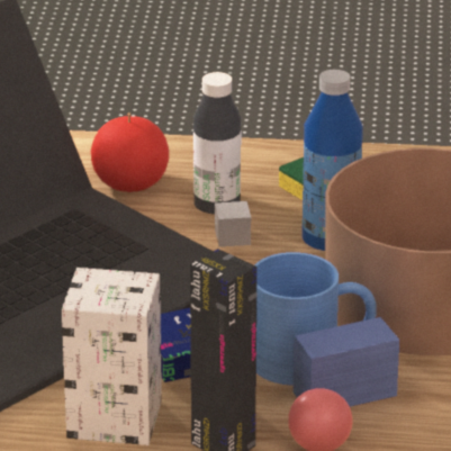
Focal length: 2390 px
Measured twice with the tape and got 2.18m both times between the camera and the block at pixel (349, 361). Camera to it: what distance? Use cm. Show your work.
Depth = 218.0 cm, as given
So the depth is 218.0 cm.
